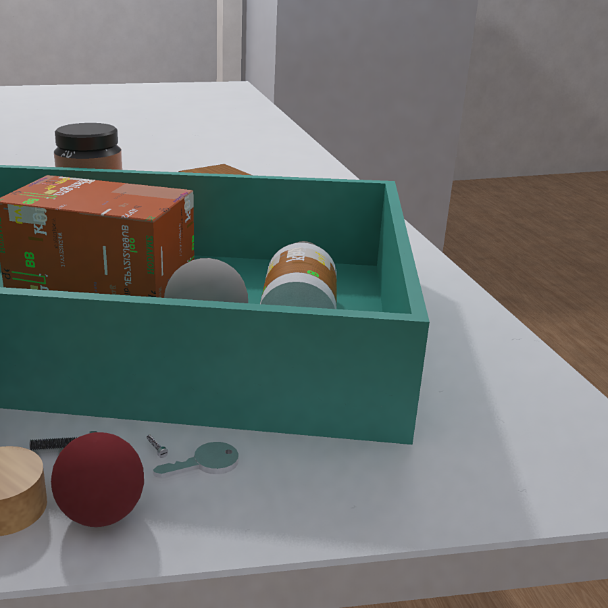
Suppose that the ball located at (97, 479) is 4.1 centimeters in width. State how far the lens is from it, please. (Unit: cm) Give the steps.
Actual size = 4.1 cm (given)
Opposite edges: (51, 479), (143, 479)
Apparent size = 143 - 51 = 92 px
Focal length ≈ 740 px
Distance = focal length * actual size / apparent size = 740 * 4.1 / 92 = 33.0 cm
